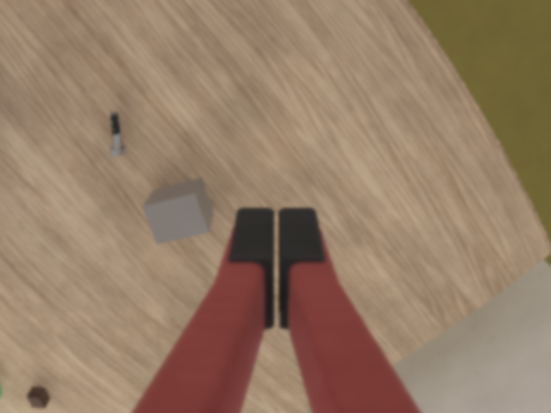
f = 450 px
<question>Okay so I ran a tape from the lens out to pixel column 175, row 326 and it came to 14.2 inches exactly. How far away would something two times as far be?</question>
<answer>28.4 inches</answer>
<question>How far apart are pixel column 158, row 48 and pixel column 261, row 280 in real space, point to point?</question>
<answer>9.8 inches</answer>
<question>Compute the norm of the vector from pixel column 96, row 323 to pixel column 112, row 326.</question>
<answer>0.6 inches</answer>
